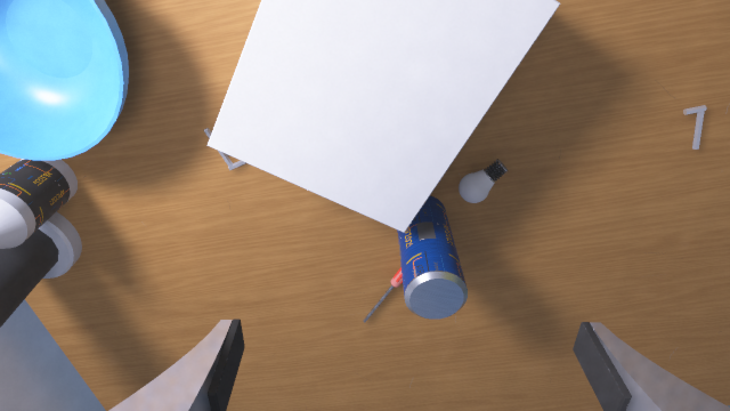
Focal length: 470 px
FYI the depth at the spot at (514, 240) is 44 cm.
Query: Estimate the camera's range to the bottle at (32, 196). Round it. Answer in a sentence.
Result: The camera depth at the bottle at (32, 196) is 36 cm.
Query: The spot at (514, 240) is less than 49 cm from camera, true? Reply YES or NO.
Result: YES.
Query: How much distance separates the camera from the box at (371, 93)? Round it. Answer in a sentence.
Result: In camera coordinates, the box at (371, 93) has a depth of 29 cm.
